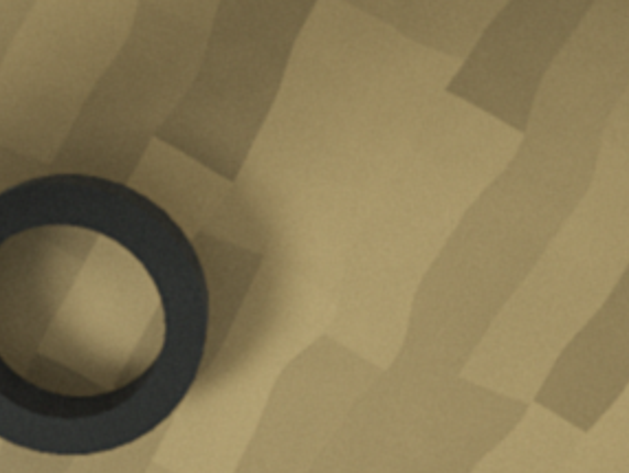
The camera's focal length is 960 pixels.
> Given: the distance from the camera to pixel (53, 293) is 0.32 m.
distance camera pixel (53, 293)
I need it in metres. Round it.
0.32 m
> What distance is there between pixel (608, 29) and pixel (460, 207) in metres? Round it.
0.07 m
